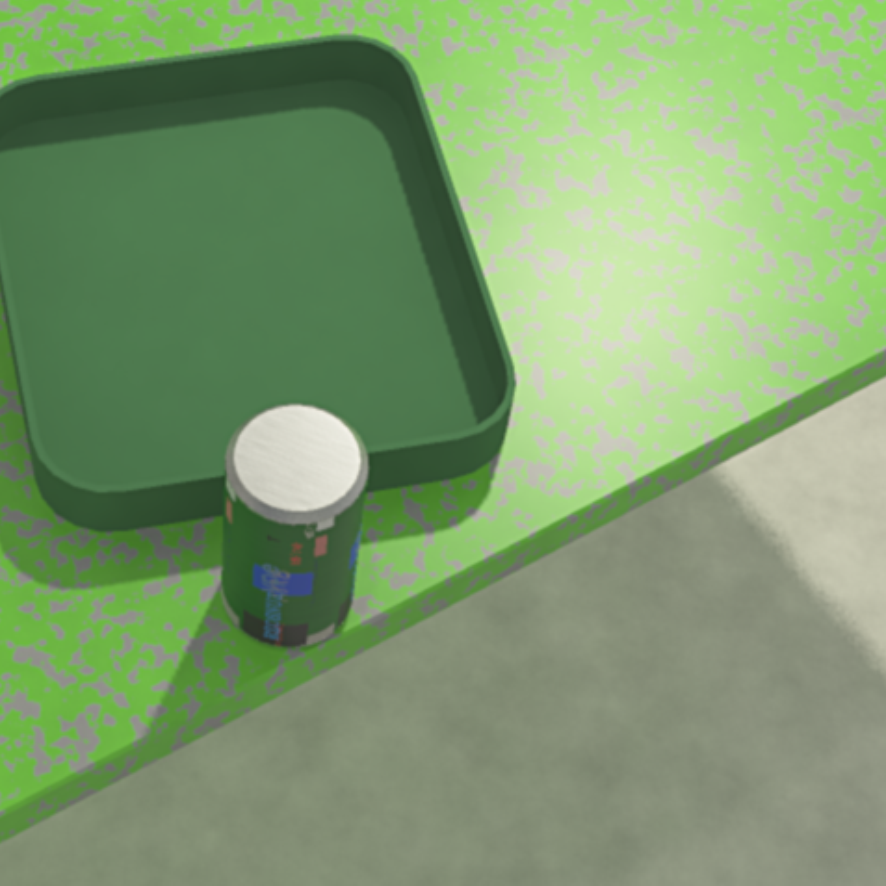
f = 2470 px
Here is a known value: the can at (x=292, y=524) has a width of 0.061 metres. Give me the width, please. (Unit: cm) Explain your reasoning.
Real size ≈ 6.1 cm, as given
So the width is 6.1 cm.
